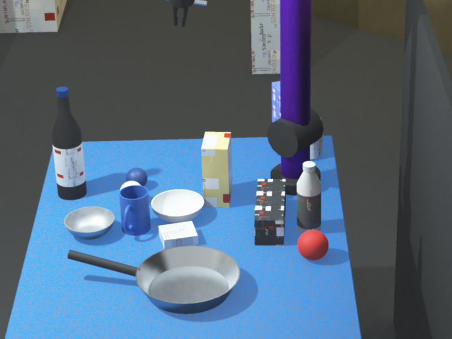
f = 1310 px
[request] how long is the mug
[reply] 0.12 m
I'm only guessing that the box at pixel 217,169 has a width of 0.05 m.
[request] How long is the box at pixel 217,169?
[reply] 0.19 m
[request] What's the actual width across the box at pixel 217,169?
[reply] 0.08 m
